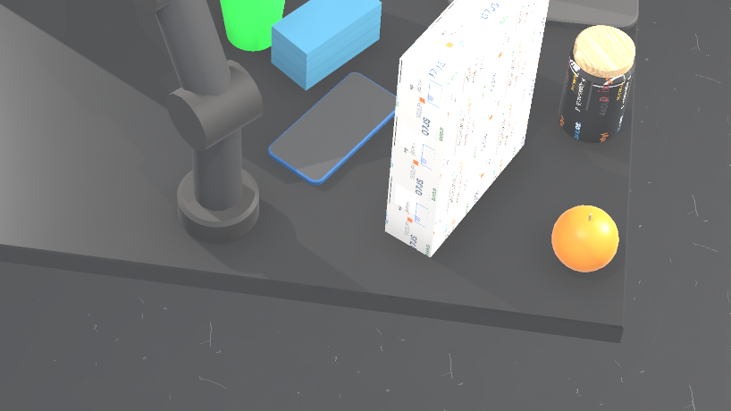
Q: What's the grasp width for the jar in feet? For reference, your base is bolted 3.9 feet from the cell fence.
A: Approx. 0.2 feet.
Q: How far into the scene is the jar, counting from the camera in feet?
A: Approx. 6 feet.
